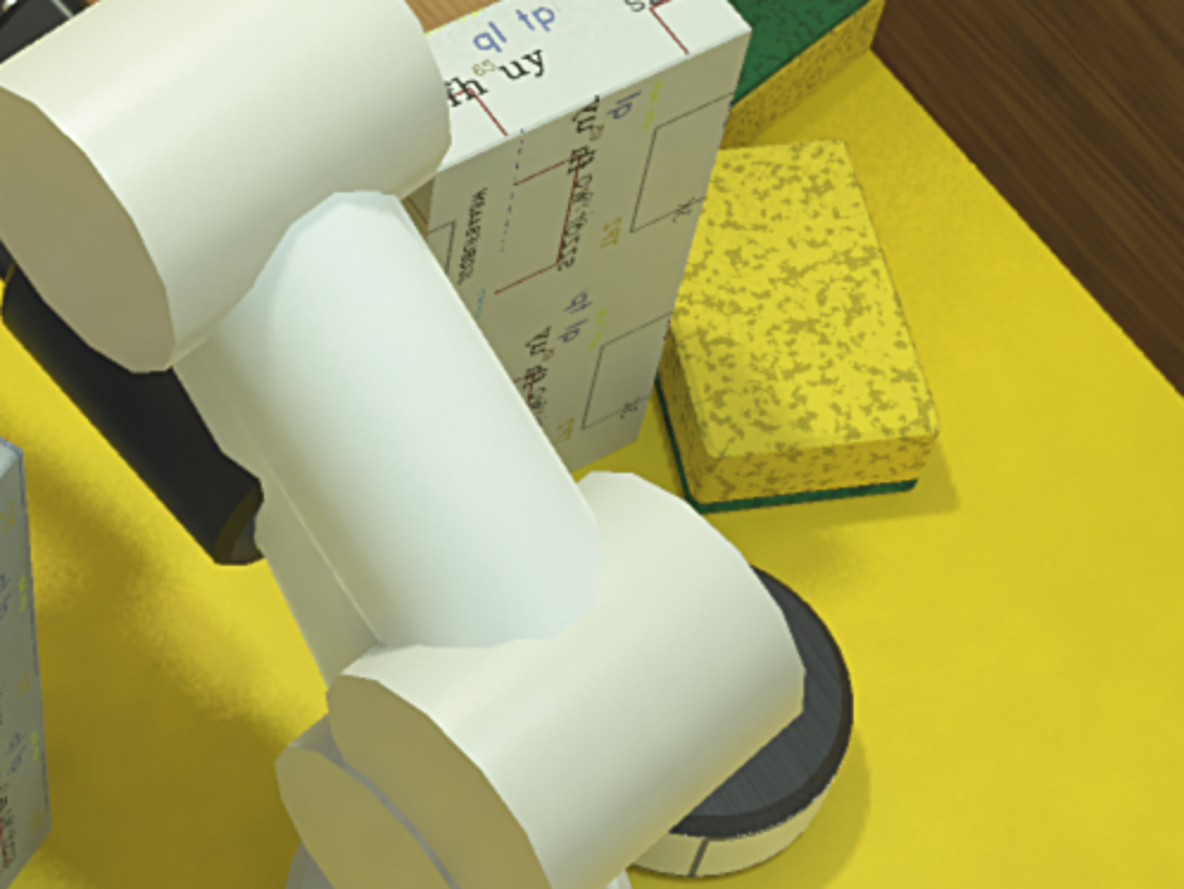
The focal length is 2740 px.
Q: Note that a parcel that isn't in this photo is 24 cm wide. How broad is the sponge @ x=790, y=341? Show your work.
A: Depth ≈ 79.7 cm
Opposite edges: (666, 337), (902, 310)
Span in pixels = √((902 − 666)² + (337 − 310)²) = 238 px
True span = depth × span in pixels / focal length = 79.7 × 238 / 2740 = 6.9 cm
